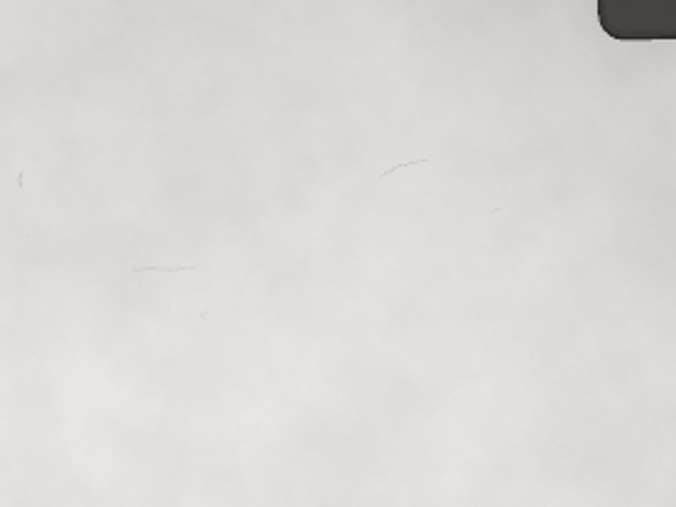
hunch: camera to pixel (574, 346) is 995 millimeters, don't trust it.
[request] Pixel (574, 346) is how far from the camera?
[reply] 949 millimeters.
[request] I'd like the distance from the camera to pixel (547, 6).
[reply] 980 millimeters.
